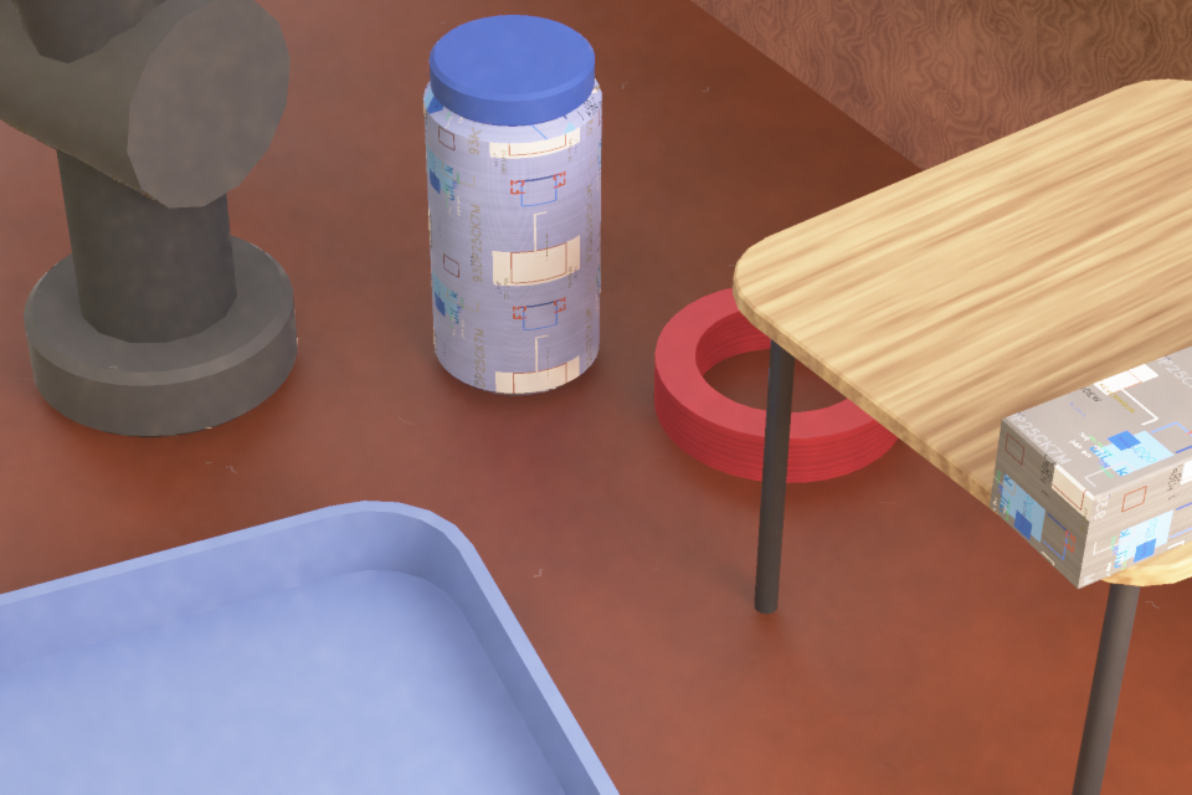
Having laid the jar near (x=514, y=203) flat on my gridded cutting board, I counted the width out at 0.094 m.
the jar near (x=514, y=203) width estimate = 0.094 m
